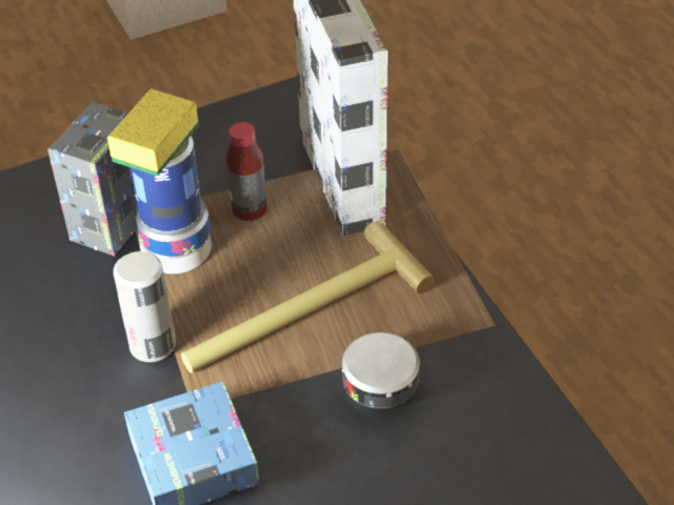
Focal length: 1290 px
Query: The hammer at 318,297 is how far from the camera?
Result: about 1.5m
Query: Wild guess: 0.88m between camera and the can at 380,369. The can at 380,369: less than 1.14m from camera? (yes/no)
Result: no
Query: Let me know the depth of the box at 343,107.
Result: about 1.44m
